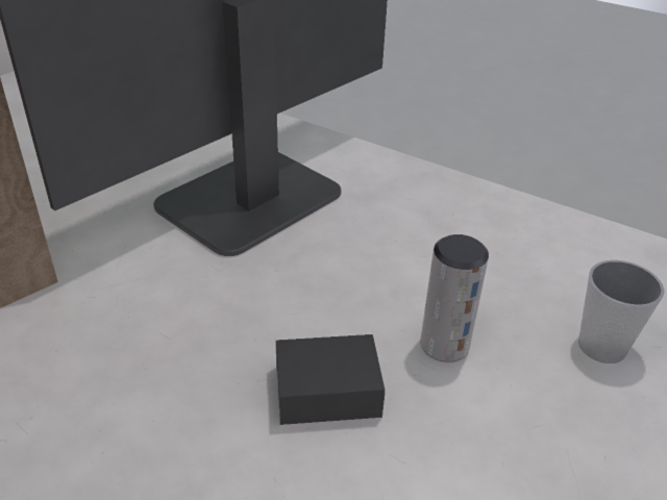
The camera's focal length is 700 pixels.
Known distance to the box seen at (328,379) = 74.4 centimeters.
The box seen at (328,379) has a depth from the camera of 74.4 centimeters.
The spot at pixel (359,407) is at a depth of 74.8 centimeters.
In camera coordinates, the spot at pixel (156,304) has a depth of 89.6 centimeters.
